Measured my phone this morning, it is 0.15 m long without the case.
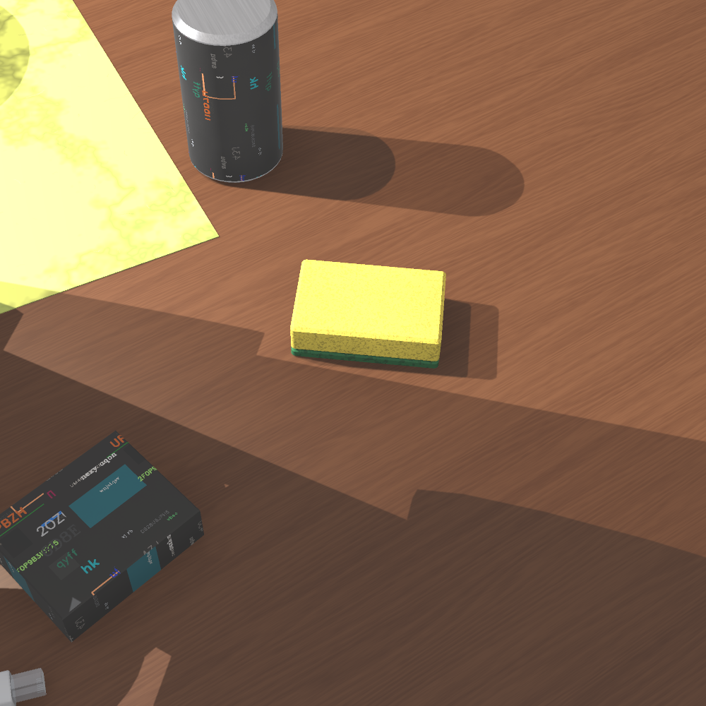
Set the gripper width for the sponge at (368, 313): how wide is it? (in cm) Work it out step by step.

Depth ≈ 70.5 cm
Opposite edges: (363, 361), (372, 265)
Size in the image = √((372 − 363)² + (361 − 265)²) = 96 px
Focal length ≈ 1150 px
Real size = depth × size in the image ÷ focal length = 70.5 × 96 ÷ 1150 = 5.9 cm
